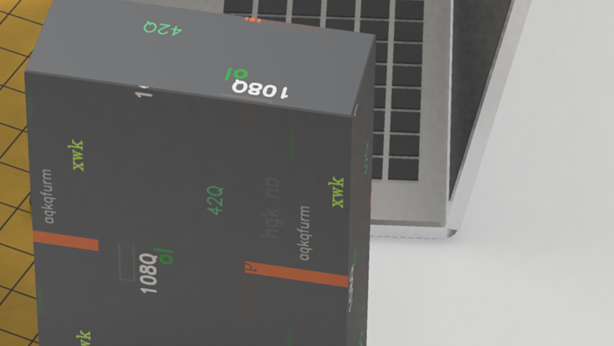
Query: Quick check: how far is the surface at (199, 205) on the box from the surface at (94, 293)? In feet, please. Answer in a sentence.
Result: The distance from the surface at (199, 205) on the box to the surface at (94, 293) is 0.3 ft.
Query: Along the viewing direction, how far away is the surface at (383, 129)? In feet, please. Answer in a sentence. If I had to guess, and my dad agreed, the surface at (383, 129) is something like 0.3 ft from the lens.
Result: The surface at (383, 129) has a depth from the camera of 6.3 ft.
